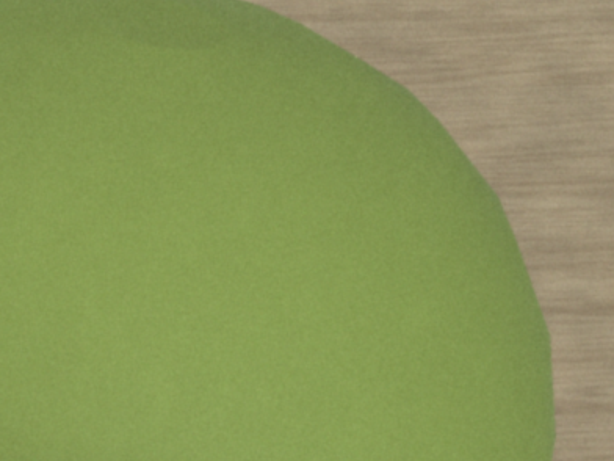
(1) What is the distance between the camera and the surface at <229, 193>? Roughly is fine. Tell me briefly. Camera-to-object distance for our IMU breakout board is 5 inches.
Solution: 11 inches.
